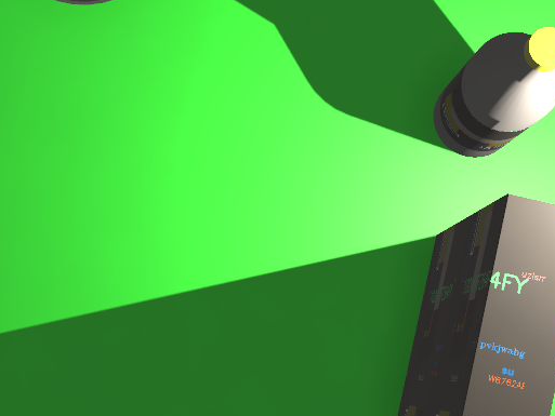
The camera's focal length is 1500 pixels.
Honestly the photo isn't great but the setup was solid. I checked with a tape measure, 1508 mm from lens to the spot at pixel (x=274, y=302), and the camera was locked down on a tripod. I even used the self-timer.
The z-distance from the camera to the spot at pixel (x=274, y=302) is 1508 mm.
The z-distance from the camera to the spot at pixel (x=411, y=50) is 1544 mm.
